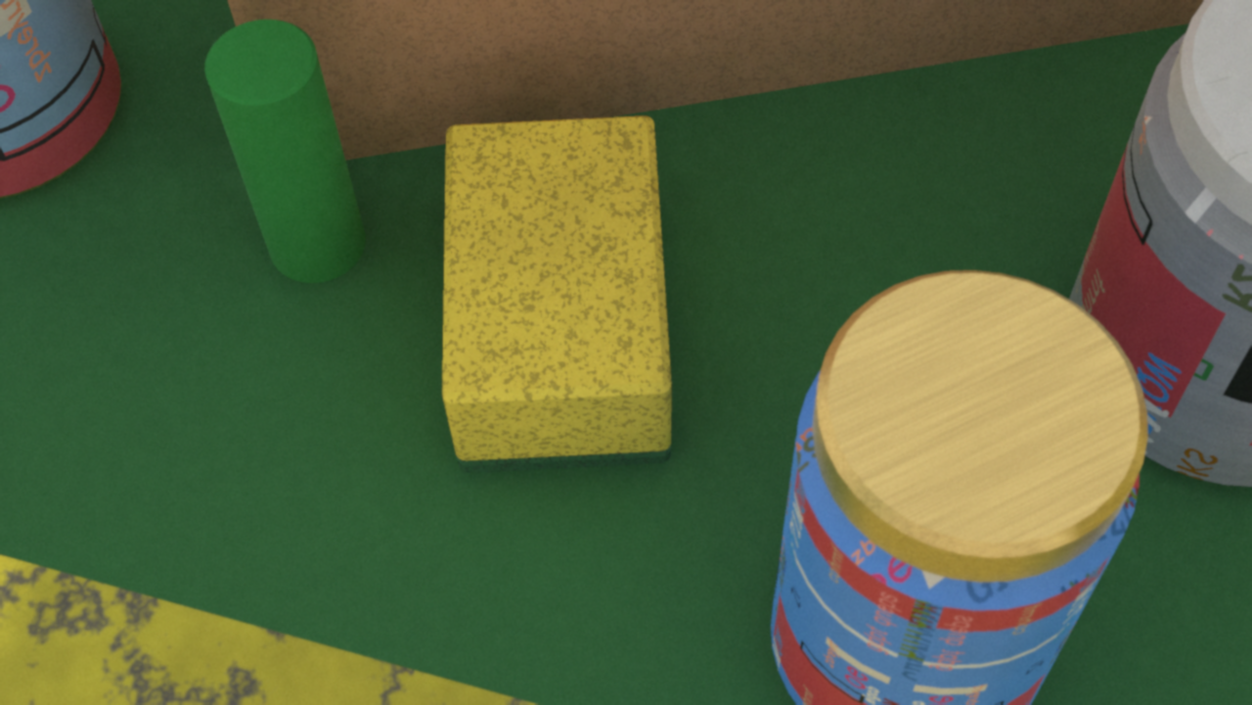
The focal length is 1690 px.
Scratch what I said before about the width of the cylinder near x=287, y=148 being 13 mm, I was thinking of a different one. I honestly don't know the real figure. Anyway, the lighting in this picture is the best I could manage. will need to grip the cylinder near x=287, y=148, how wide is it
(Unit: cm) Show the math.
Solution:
Distance ~ 43.5 cm
Edge pixels: (237, 164), (339, 137)
Apparent span = sqrt((339 - 237)**2 + (164 - 137)**2) = 106 px
Physical span = distance * apparent span / focal length = 43.5 * 106 / 1690 = 2.7 cm
